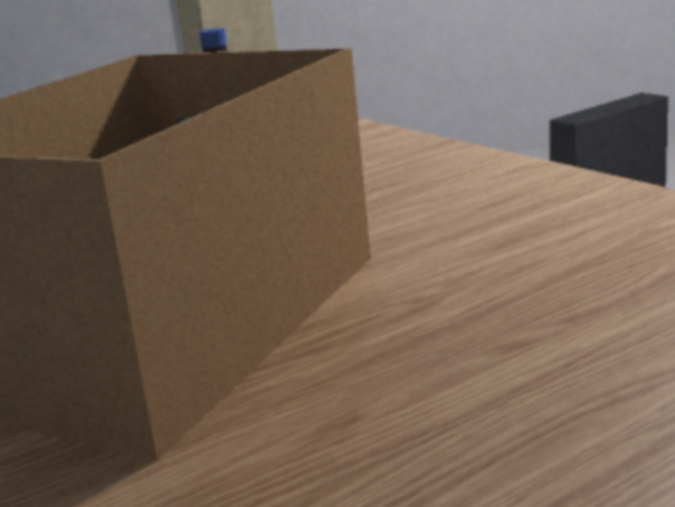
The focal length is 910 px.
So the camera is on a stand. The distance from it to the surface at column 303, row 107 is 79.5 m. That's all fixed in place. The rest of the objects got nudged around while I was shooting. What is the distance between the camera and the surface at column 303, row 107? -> I think there's been a mix-up: it looks like 79.5 centimeters, not 79.5 m.
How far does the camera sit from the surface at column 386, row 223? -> approx. 105.1 centimeters
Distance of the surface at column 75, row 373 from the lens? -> approx. 64.6 centimeters
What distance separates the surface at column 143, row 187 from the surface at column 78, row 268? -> approx. 7 centimeters
